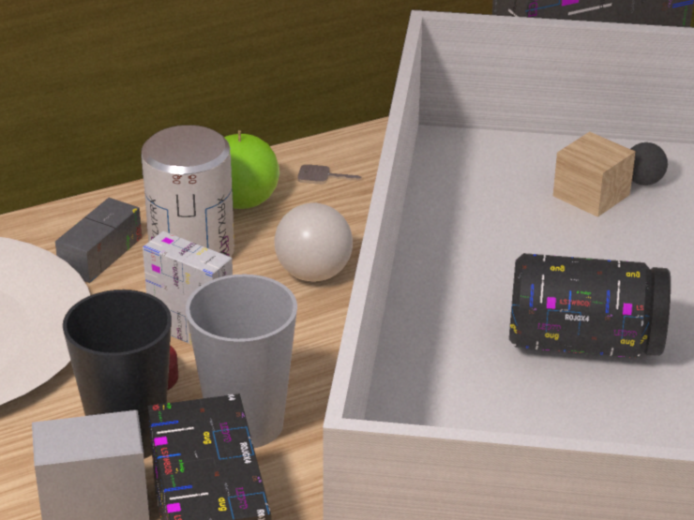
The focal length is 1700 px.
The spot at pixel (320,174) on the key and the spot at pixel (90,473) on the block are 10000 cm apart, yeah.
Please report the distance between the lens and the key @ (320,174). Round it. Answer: Approximately 159 cm
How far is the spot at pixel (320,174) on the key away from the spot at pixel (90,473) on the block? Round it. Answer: I think there's been a mix-up: it looks like 50 cm, not 10000 cm.
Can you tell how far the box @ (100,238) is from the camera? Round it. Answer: Approximately 144 cm
